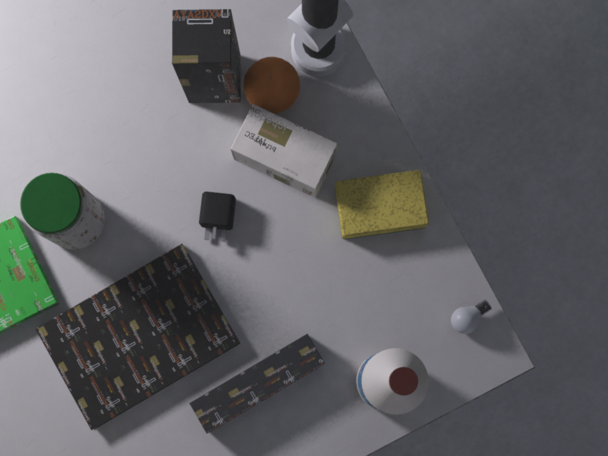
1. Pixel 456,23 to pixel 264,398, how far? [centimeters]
Around 106 cm
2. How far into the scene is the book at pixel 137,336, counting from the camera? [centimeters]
Around 148 cm
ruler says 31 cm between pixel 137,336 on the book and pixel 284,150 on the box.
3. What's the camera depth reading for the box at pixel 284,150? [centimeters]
Around 145 cm
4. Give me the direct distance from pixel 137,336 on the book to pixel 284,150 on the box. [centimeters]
31 cm
